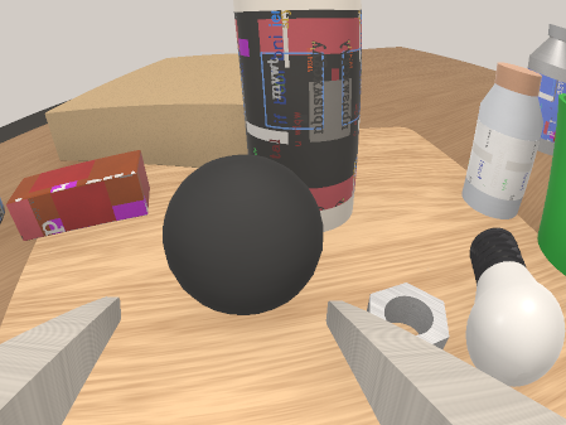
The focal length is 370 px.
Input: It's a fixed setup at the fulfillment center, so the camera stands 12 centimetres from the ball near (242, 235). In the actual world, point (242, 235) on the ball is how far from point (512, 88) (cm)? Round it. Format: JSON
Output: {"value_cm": 19}
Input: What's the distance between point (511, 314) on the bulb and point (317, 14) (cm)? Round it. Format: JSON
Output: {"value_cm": 14}
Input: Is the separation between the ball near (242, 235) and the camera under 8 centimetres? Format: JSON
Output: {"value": false}
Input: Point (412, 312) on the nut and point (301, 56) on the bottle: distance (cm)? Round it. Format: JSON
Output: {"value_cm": 12}
